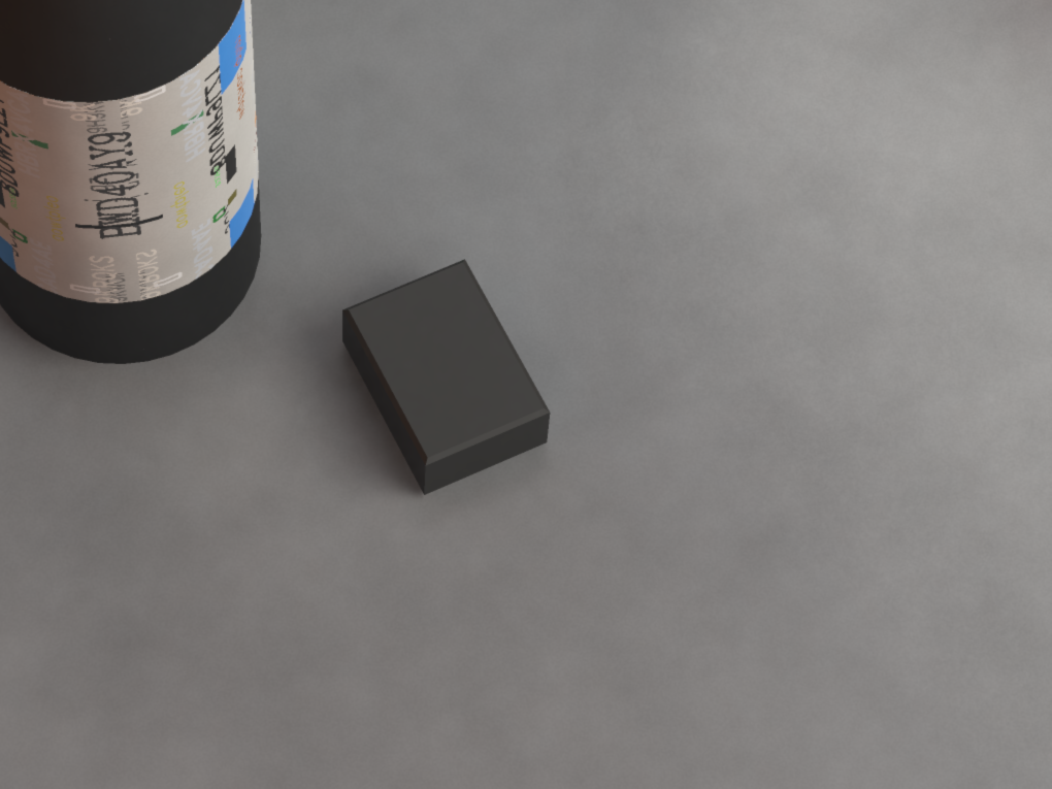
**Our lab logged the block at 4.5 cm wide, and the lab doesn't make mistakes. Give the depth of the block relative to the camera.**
110.7 cm

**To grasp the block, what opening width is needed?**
4.5 cm

